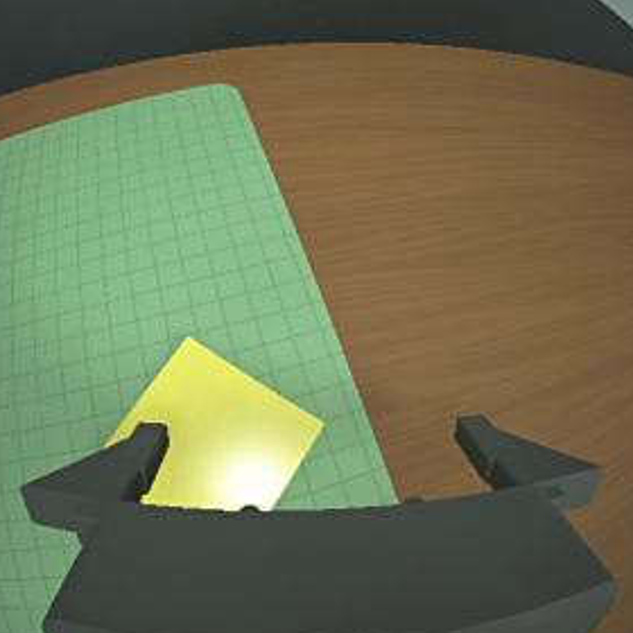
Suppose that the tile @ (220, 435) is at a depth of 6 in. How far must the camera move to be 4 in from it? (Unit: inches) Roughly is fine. 2
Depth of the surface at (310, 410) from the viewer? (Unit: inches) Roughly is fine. 7
